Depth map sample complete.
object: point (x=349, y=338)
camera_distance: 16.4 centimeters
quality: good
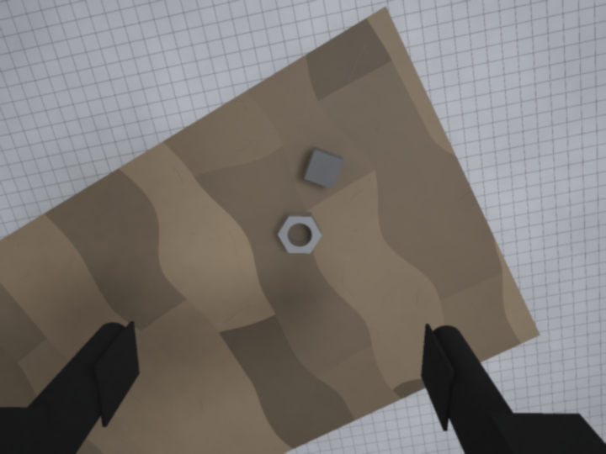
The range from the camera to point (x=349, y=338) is 16.4 centimeters.
